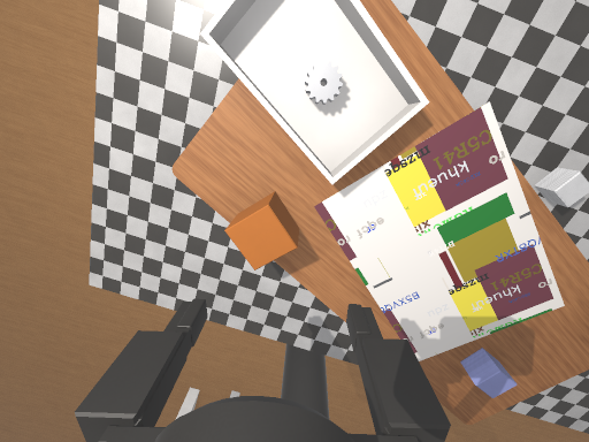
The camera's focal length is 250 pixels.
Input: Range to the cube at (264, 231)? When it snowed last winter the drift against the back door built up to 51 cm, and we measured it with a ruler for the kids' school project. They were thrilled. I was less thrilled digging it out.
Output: 26.2 cm
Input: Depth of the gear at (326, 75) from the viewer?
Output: 23.7 cm
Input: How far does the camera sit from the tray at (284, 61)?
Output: 25.2 cm
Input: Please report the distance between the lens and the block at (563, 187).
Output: 25.9 cm
